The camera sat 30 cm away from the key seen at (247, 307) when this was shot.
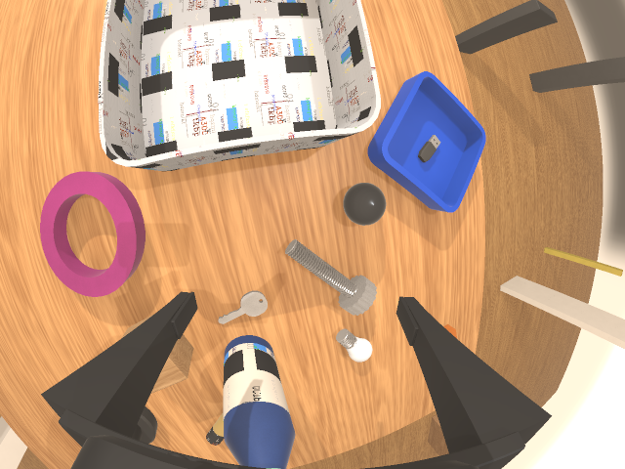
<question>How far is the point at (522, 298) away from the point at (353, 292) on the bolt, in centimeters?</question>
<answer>roughly 224.2 cm</answer>
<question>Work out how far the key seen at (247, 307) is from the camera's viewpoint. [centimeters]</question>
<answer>30 cm</answer>
